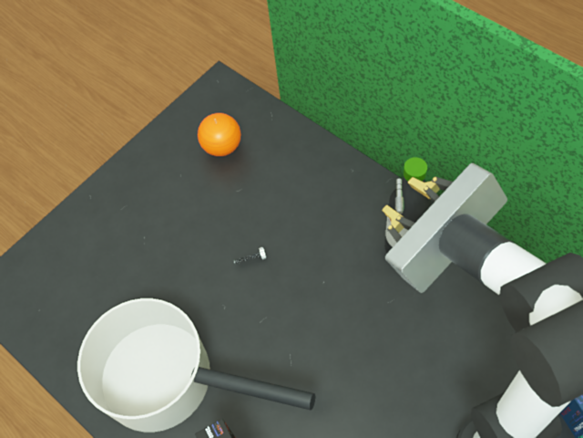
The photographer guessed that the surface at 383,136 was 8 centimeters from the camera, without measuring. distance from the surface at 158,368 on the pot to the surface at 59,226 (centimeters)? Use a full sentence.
In the real scene, the surface at 158,368 on the pot and the surface at 59,226 are separated by 32 centimeters, point to point.
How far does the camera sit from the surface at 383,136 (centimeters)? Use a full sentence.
The camera sees the surface at 383,136 at a depth of 143 centimeters.
